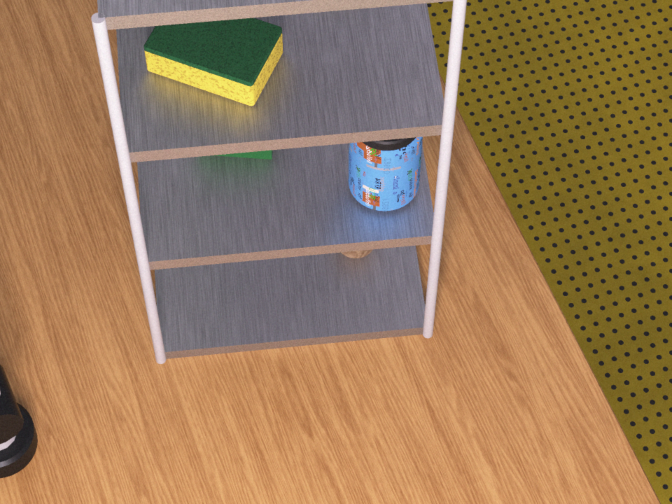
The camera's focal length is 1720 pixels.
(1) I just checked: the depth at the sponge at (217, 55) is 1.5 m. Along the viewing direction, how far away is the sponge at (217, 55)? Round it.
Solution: 1.5 m
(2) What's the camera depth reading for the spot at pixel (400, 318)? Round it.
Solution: approx. 1.8 m
